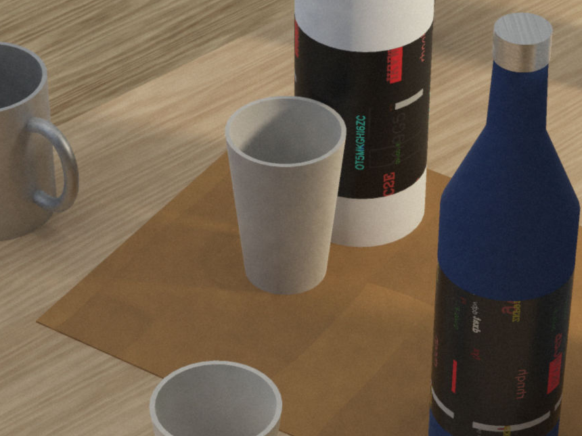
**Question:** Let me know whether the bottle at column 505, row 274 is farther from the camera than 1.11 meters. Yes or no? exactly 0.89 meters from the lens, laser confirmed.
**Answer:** No.

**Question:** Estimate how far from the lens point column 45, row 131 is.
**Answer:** 1.06 meters.

